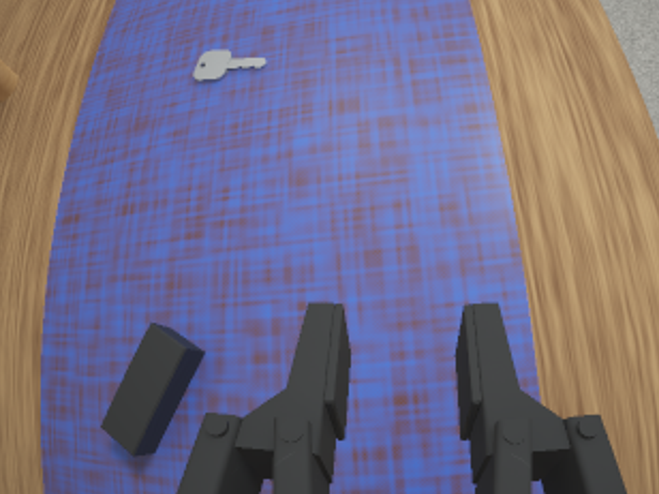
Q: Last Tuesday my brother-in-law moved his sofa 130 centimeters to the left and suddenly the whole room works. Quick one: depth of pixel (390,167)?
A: 23.6 centimeters
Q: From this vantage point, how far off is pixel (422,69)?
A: 25 centimeters
